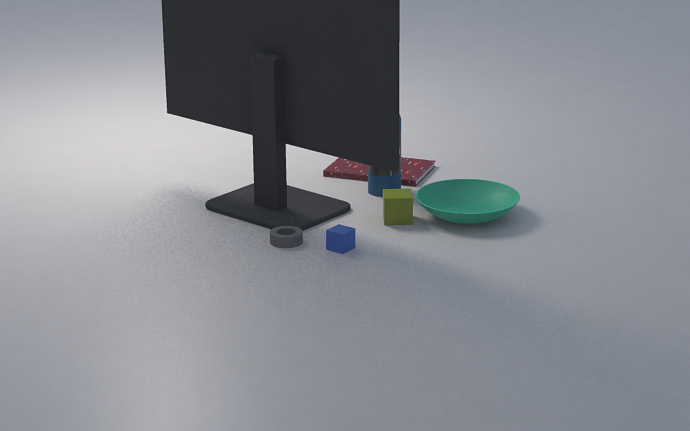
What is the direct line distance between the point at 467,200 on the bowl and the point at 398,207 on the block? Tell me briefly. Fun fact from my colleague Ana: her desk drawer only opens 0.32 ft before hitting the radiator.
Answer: Just about 0.5 ft.
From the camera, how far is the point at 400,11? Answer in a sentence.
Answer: I'd estimate 13.8 ft.
